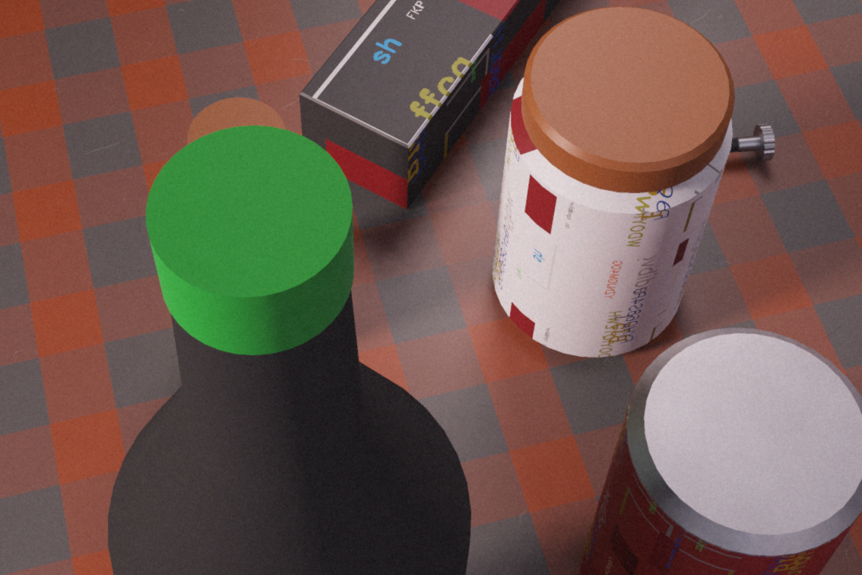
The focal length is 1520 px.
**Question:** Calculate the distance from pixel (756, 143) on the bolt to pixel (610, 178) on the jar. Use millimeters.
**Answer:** 155 mm

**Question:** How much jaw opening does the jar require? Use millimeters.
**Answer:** 68 mm

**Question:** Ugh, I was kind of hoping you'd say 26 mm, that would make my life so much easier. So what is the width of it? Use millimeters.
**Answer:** 68 mm

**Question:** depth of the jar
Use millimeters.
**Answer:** 454 mm

